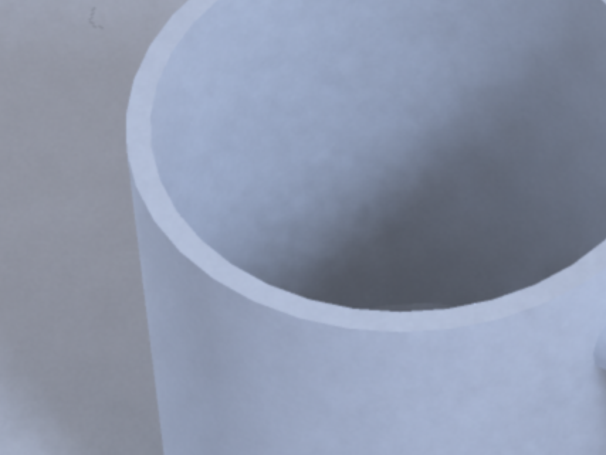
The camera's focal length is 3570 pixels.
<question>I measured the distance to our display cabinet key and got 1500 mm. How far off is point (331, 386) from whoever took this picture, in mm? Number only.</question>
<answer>424</answer>
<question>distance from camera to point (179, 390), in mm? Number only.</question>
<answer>449</answer>
